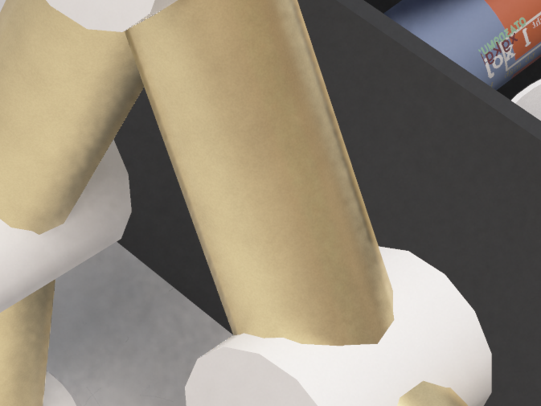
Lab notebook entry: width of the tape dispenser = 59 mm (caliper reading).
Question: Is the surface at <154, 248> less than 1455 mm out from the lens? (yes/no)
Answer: yes

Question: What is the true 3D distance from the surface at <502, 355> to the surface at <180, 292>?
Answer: ~219 mm

